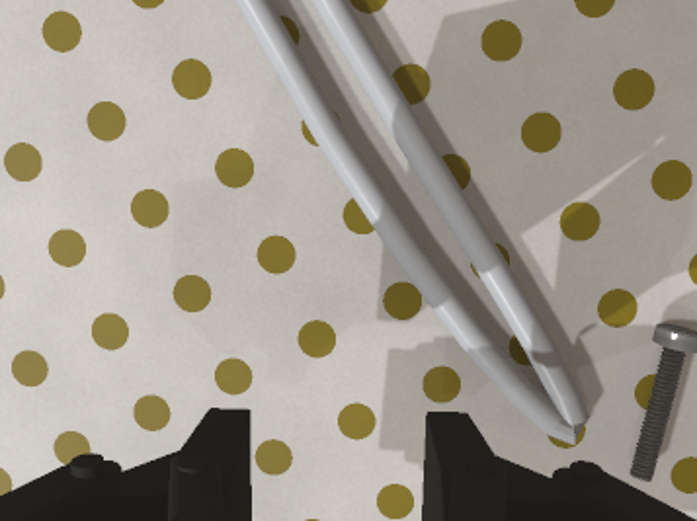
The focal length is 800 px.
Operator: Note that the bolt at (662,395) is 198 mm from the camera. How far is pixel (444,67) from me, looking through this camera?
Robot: 196 mm.
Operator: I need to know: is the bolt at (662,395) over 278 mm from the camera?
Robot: Nope.
